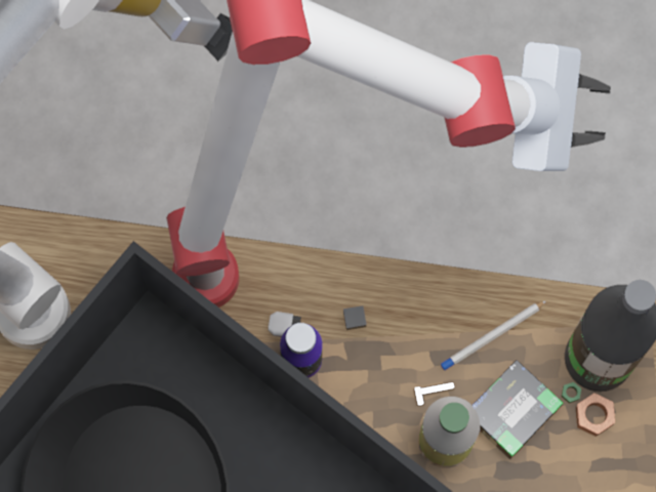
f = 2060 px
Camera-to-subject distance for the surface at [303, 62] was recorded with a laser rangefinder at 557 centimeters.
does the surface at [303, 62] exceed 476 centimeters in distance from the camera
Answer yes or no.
Yes

